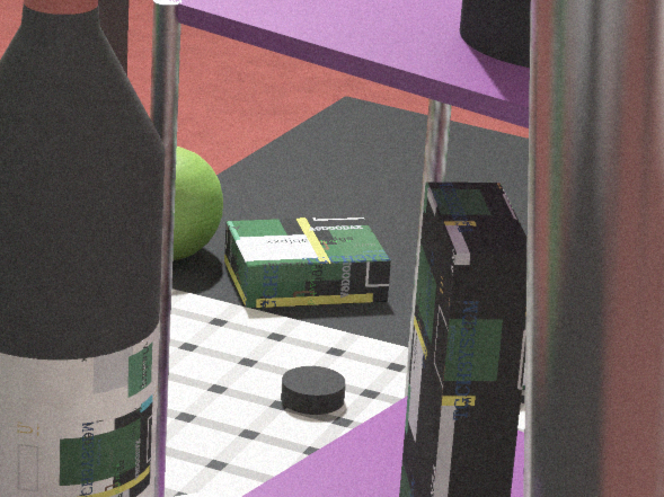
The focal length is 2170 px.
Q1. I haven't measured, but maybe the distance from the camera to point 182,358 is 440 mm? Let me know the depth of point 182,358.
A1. 1251 mm

